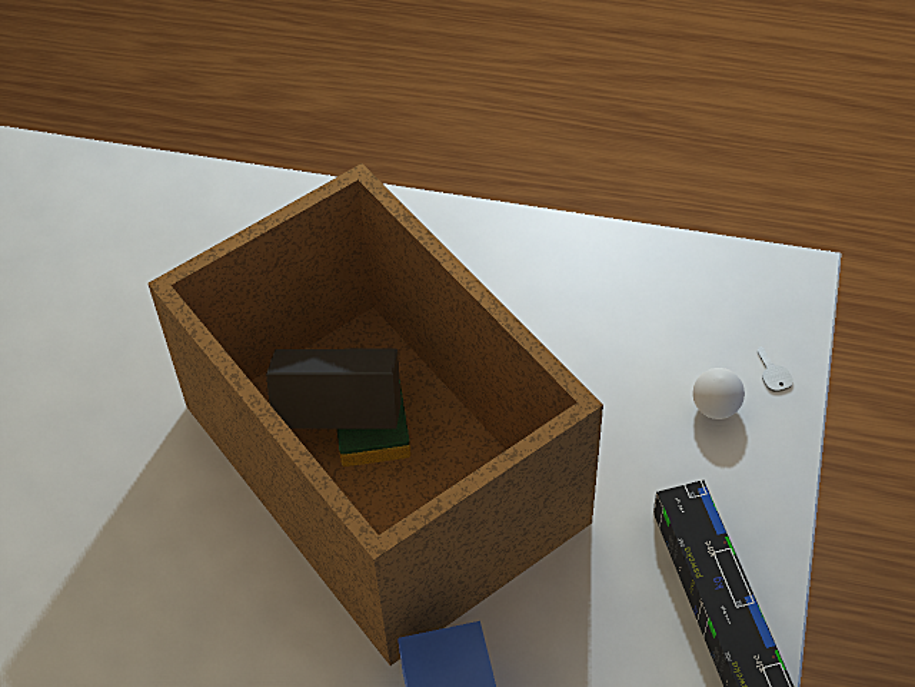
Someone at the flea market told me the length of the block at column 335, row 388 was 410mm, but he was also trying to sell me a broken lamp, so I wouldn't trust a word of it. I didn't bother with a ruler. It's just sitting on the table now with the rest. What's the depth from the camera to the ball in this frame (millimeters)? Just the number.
1205
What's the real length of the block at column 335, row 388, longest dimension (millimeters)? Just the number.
106
